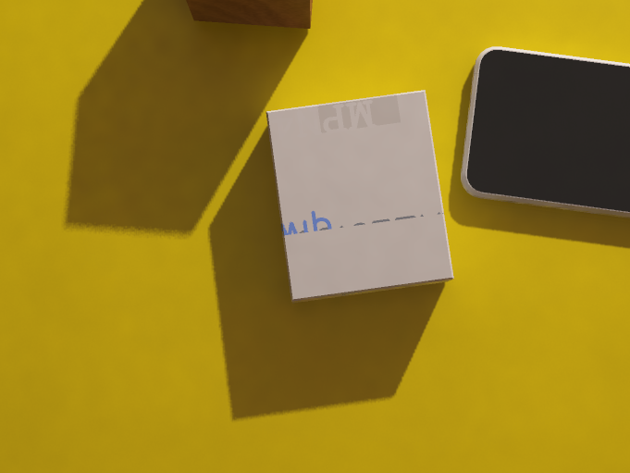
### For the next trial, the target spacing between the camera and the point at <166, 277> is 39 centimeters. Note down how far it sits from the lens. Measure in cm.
50.7

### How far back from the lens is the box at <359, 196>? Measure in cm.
48.2

